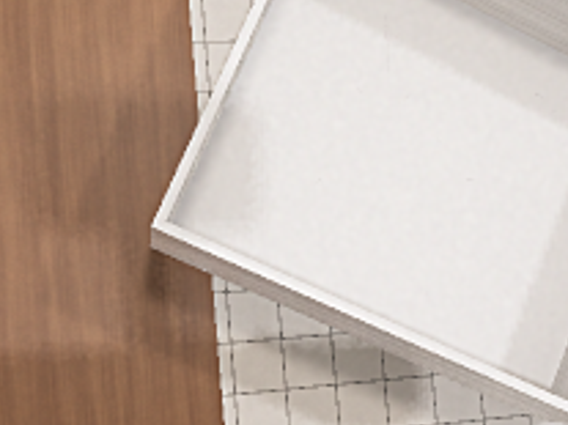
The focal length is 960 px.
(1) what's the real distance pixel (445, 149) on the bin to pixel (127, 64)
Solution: 12.9 cm
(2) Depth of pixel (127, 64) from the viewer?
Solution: 38.2 cm
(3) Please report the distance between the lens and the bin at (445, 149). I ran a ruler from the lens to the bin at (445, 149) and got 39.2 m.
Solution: About 39.2 cm, going by the photo. Is 39.2 m a typo?
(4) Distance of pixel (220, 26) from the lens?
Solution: 39 cm
